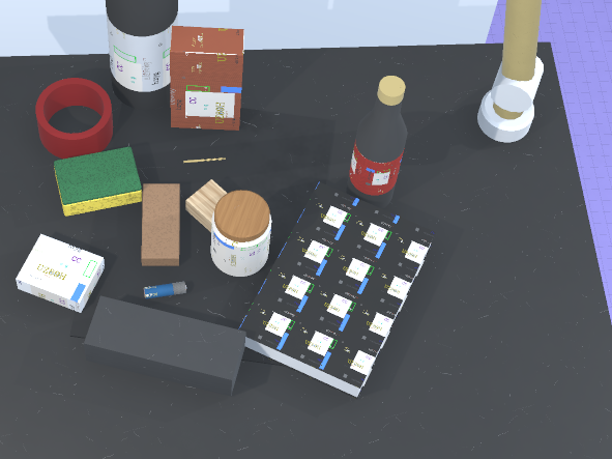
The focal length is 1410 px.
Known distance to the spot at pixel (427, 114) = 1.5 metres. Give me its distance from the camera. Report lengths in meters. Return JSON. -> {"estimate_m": 1.5}
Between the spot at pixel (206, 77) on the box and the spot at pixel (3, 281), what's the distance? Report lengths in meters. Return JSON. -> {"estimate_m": 0.28}
